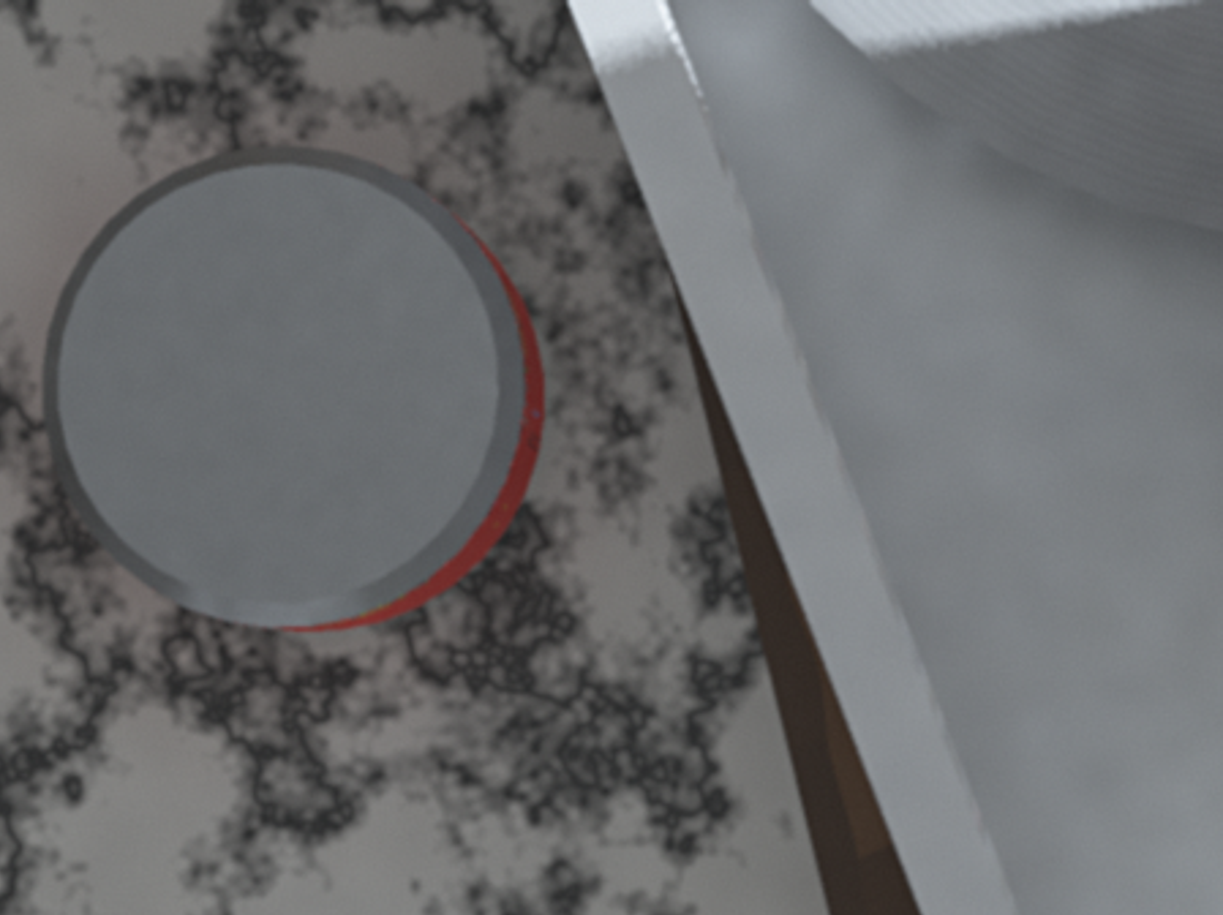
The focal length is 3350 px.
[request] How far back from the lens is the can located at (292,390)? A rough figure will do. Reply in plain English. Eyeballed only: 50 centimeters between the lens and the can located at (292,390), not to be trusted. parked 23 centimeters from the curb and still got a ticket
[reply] Estimated at 59 centimeters.
